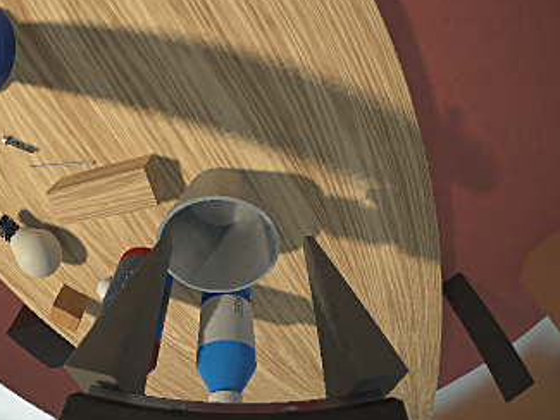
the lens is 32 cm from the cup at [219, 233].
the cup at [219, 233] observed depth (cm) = 32
